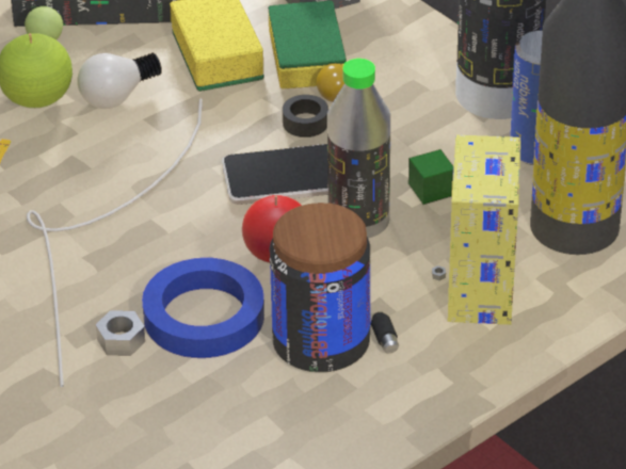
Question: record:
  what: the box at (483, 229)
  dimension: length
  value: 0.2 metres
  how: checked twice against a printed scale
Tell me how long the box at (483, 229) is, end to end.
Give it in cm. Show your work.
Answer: Real size ~ 20.0 cm (as stated)
So the length is 20.0 cm.
